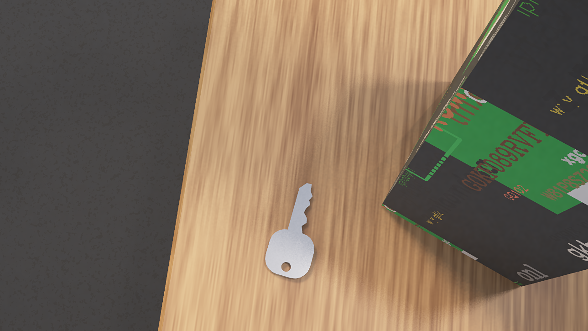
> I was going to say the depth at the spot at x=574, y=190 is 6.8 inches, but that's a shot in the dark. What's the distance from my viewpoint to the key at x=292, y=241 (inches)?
10.8 inches
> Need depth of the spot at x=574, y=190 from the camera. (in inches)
6.6 inches
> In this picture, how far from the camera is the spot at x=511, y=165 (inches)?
6.9 inches
